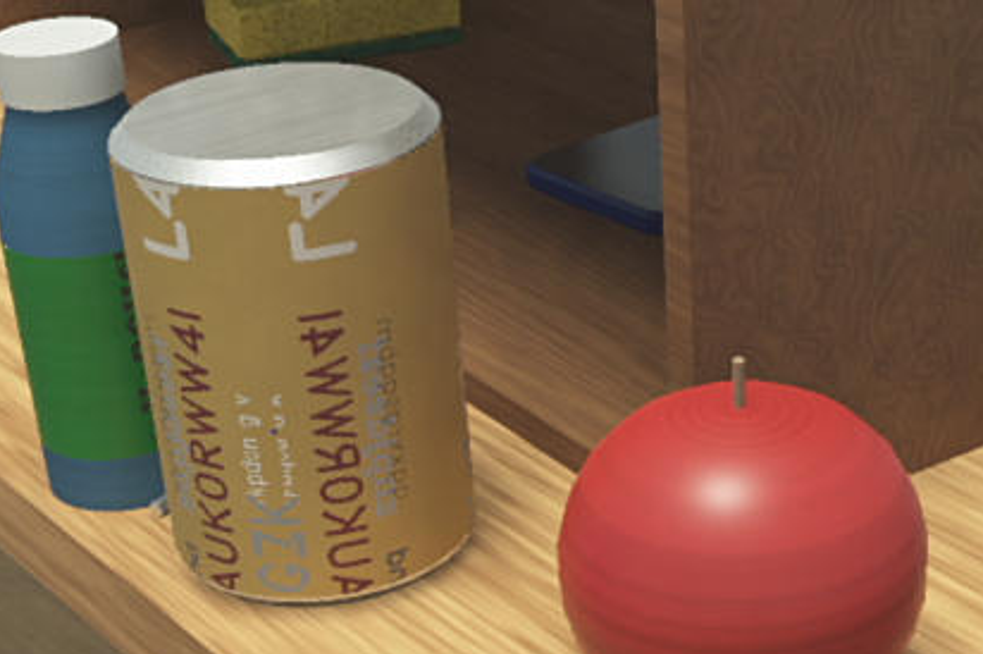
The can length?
About 12.6 centimeters.

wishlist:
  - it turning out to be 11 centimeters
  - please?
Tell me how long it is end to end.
About 12.6 centimeters.

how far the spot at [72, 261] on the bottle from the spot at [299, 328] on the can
About 8.2 centimeters.

